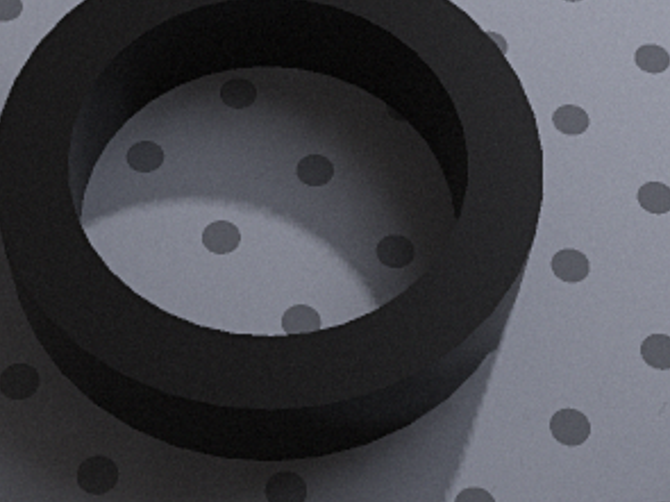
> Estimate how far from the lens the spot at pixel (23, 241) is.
Roughly 11.9 inches.
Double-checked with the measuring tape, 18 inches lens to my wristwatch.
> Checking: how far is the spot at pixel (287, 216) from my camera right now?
Roughly 13.2 inches.
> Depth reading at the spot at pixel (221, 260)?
Roughly 13 inches.
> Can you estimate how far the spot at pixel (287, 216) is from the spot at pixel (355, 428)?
Roughly 2.1 inches.
